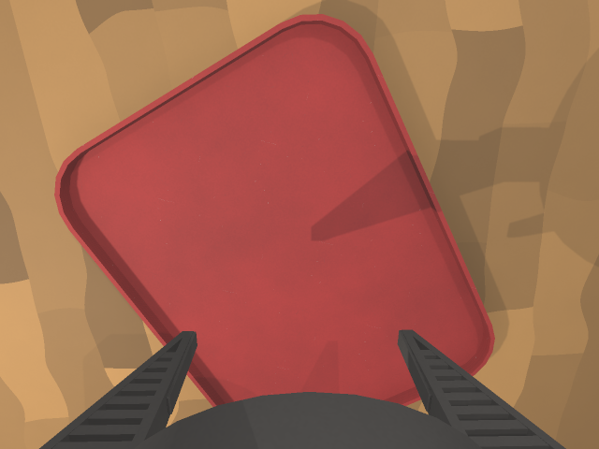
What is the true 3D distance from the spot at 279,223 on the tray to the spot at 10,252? I'd say 13.4cm.
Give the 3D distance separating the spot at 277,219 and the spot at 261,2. It's about 9.1cm.
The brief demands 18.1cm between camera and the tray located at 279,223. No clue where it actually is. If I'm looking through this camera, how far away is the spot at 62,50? About 15.4cm.
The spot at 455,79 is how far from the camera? Its depth is about 16cm.
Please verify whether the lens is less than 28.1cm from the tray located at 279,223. Yes
